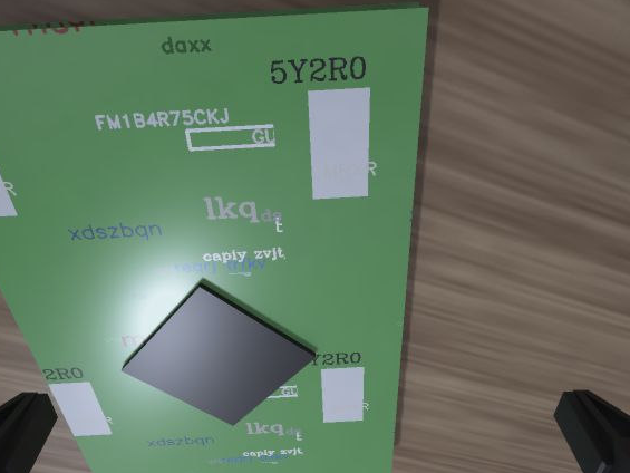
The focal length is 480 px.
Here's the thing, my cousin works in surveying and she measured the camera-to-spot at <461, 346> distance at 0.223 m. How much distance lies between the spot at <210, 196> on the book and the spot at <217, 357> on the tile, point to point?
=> 0.074 m
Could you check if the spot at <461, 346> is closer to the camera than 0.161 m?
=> no
